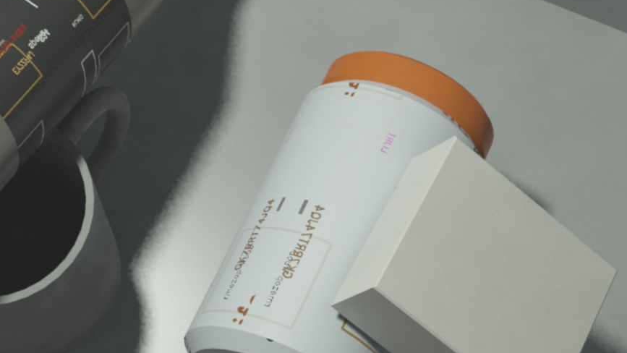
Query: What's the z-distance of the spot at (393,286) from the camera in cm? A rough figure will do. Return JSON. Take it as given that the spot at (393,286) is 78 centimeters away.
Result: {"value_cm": 78}
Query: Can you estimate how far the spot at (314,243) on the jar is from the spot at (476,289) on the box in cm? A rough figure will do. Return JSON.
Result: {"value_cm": 8}
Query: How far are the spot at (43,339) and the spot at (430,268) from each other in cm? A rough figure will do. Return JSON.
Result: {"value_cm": 25}
